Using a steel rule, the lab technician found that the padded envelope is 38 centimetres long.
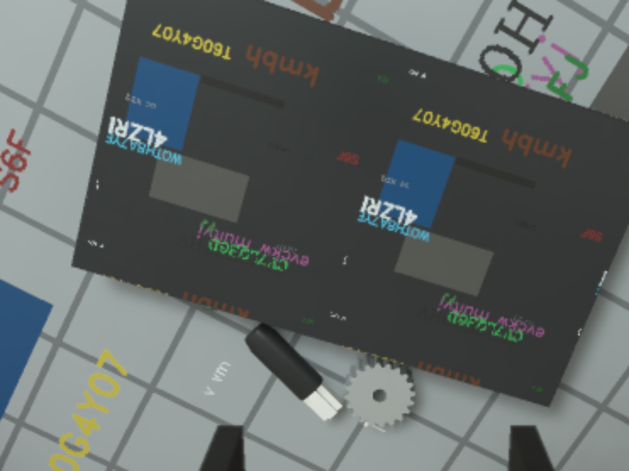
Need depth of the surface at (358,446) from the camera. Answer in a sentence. It's 37.5 centimetres away.
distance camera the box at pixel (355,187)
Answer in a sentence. The camera is 31.4 centimetres from the box at pixel (355,187).
